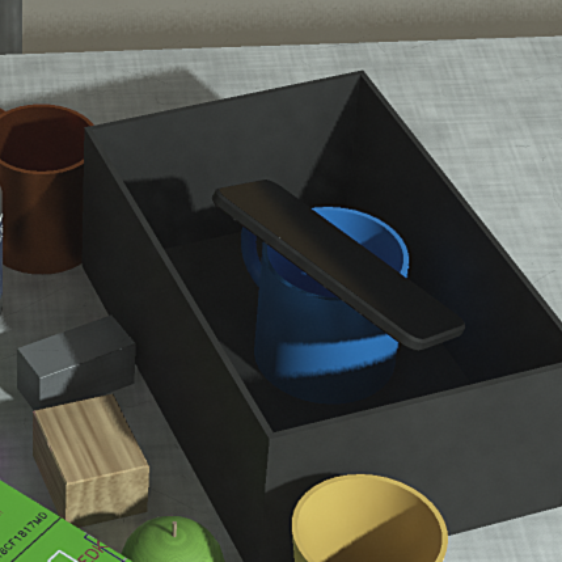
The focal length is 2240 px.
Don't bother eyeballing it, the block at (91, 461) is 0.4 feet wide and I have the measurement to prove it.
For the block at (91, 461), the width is 0.4 feet.
